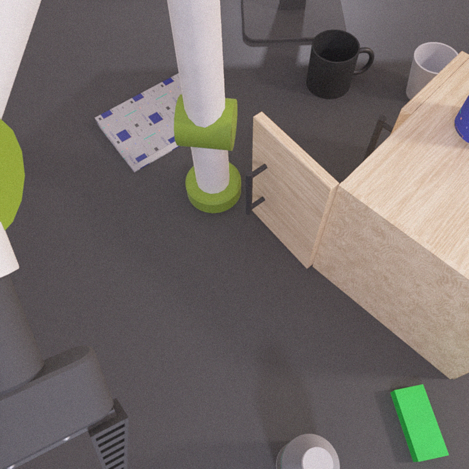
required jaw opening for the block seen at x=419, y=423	5 cm.
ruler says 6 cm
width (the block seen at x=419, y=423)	6 cm.
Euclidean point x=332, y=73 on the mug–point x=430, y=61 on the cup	26 cm.
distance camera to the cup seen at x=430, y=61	117 cm.
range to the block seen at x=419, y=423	82 cm.
